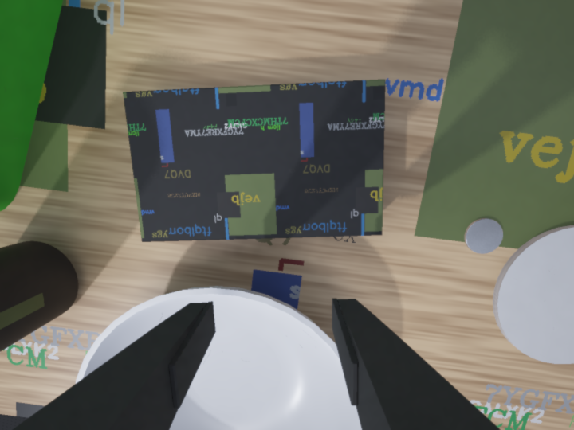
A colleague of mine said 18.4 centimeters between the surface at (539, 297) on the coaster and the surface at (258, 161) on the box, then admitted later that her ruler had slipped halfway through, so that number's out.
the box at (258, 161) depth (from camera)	13.1 centimeters
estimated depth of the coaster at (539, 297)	16.3 centimeters
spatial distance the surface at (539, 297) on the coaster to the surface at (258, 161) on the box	19 centimeters
